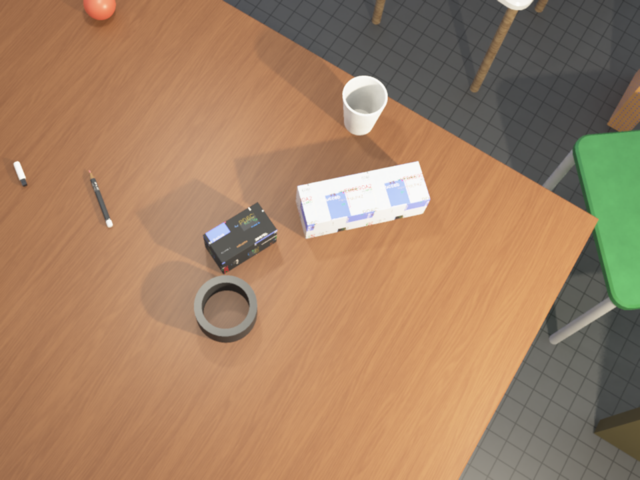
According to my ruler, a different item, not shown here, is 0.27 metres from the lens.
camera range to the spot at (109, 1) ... 1.49 metres
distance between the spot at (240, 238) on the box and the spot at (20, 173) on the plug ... 0.4 metres
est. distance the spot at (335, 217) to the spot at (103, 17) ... 0.57 metres
